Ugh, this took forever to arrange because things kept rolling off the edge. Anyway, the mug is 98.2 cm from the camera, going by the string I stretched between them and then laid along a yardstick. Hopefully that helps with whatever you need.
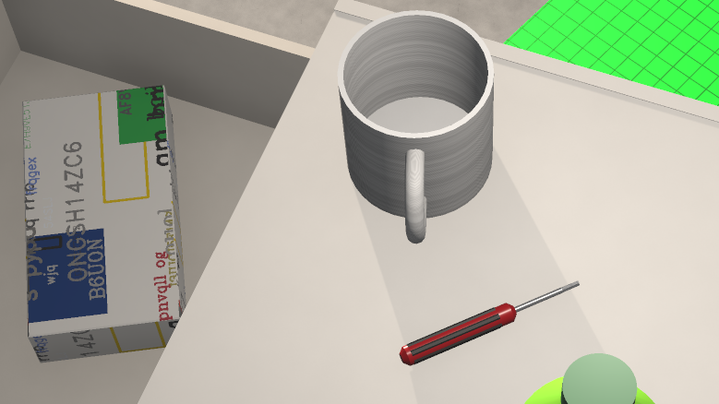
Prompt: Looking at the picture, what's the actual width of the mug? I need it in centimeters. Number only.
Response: 7.8

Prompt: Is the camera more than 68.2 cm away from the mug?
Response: yes

